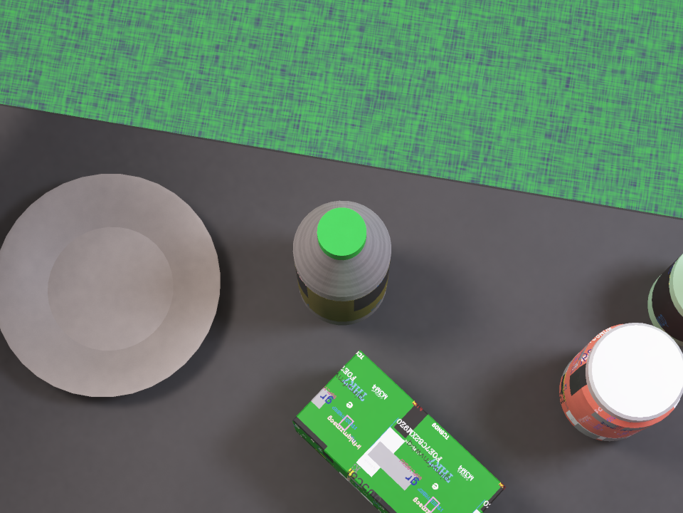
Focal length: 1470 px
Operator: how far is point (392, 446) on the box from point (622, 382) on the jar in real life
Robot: around 6 in
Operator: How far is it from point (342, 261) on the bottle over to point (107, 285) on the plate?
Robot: around 8.3 in
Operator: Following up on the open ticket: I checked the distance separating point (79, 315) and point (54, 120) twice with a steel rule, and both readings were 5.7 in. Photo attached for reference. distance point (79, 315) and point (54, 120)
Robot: 5.7 in
